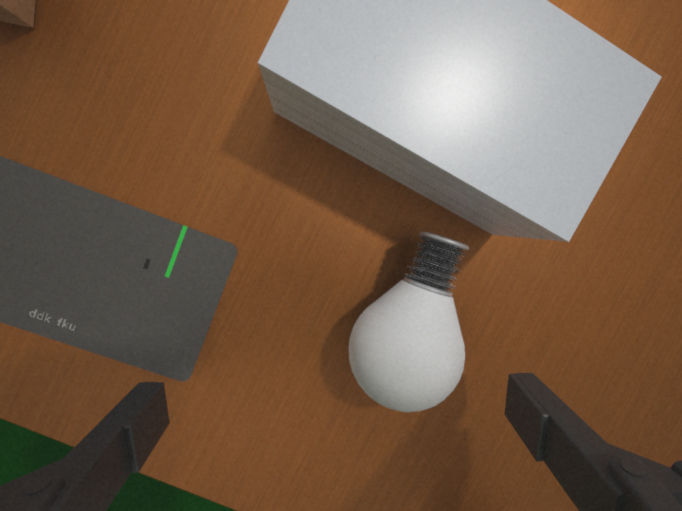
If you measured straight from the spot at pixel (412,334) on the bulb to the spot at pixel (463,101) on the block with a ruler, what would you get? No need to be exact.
0.06 m

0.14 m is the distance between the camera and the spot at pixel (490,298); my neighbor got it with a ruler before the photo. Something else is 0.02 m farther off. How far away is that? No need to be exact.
0.16 m

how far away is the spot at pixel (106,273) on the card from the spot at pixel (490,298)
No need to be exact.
0.14 m

